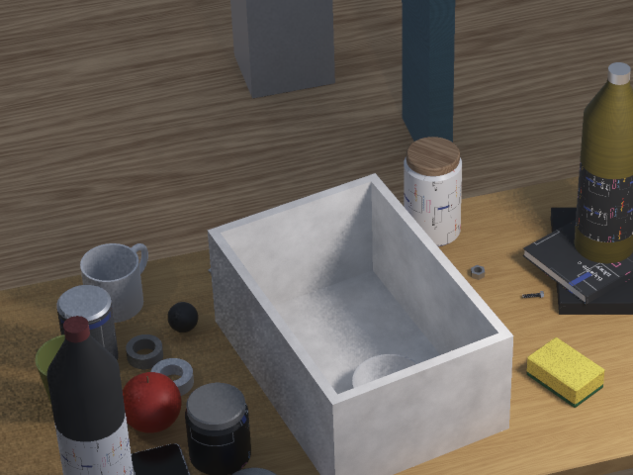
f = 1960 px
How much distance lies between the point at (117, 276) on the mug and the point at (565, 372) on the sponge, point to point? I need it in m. That's roughly 0.67 meters.
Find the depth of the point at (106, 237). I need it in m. Roughly 4.16 meters.
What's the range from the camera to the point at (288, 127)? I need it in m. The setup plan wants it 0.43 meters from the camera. Close to 4.44 meters.
